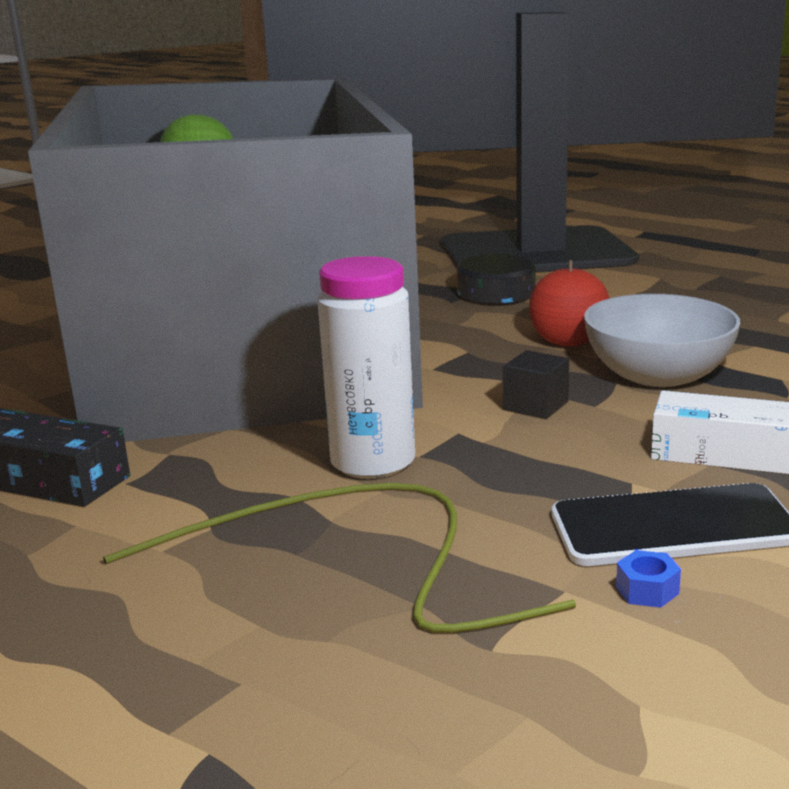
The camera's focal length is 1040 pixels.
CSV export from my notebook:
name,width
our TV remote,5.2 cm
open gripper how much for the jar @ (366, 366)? I'd put it at 5.9 cm.
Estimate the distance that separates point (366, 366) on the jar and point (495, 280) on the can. They're about 40.3 cm apart.
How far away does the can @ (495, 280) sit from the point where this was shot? Close to 108 cm.
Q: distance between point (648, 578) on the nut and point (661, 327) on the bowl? Looks like 40.9 cm.
